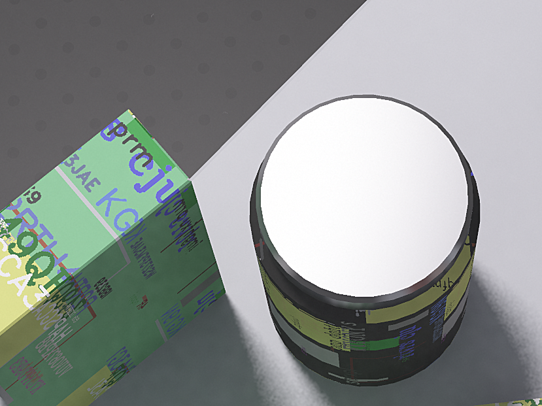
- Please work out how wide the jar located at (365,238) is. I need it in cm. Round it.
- 8 cm.
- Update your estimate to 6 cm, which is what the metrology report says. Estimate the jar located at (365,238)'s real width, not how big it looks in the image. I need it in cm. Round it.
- 6 cm.
